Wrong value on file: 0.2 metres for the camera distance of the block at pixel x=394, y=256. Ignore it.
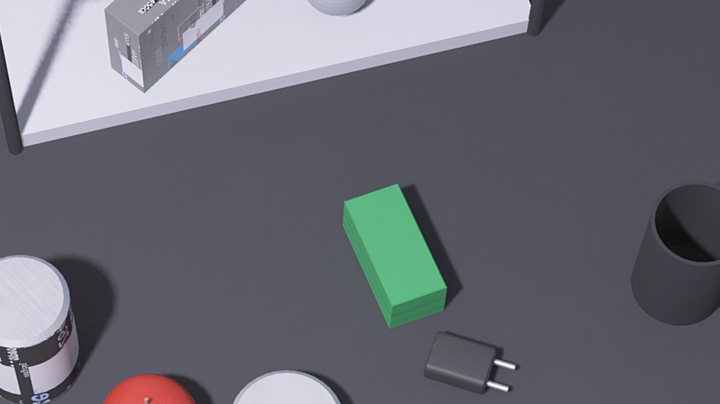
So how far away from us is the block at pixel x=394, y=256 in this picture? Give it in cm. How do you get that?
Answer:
Physical size ≈ 10.3 cm
Endpoints: (366, 194), (422, 317)
Size in the image = √((422 − 366)² + (317 − 194)²) = 135 px
Focal length ≈ 2200 px
Distance = focal length × physical size / size in the image = 2200 × 10.3 / 135 = 167.9 cm
